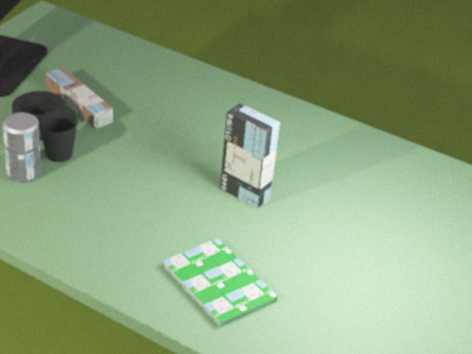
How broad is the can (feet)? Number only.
0.2

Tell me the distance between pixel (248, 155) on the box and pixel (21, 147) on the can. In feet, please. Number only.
1.4

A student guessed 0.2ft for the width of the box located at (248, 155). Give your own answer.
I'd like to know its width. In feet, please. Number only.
0.3

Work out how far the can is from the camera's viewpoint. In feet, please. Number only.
6.3

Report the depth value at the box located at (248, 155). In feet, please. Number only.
6.2

